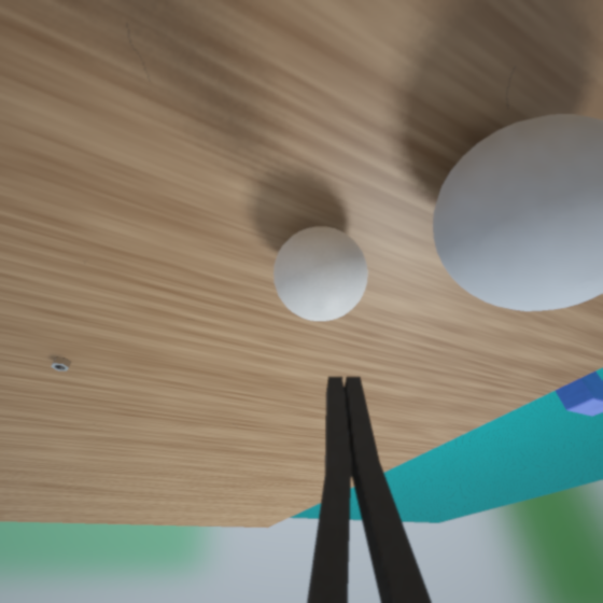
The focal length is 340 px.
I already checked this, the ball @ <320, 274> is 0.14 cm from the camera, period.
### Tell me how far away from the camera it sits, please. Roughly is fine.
I think there's been a mix-up: it looks like 0.14 metres, not 0.14 cm.

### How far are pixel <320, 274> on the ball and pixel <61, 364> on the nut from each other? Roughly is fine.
0.2 metres.

